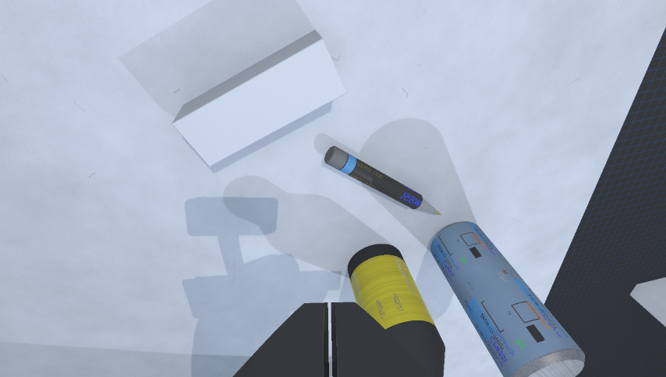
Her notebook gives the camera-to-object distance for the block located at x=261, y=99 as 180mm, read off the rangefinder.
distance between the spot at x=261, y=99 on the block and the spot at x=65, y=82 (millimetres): 118
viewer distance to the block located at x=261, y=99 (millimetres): 180
